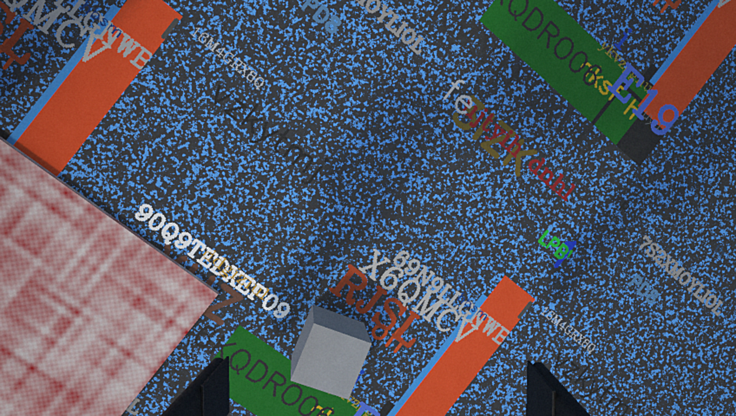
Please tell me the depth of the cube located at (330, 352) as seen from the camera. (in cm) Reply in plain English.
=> I'd estimate 17.6cm.
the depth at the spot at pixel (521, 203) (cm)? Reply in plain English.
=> It's roughly 20.4cm from the lens.
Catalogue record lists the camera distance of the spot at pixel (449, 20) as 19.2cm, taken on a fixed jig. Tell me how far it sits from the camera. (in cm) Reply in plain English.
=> Depth: 19.2cm.
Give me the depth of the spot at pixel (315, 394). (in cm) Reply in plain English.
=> The camera is 20.1cm from the spot at pixel (315, 394).
